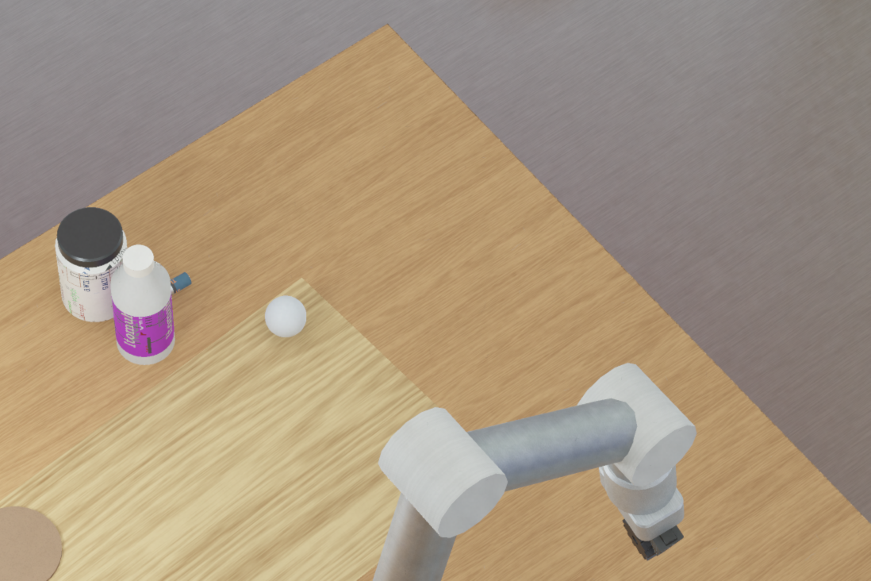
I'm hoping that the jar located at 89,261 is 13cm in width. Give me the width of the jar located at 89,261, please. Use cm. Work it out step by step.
Depth ≈ 335.9 cm
Edges: (56, 258), (117, 268)
Apparent size = sqrt((117 - 56)^2 + (268 - 258)^2) = 62 px
Focal length ≈ 3380 px
Actual size = depth * apparent size / focal length = 335.9 * 62 / 3380 = 6.2 cm
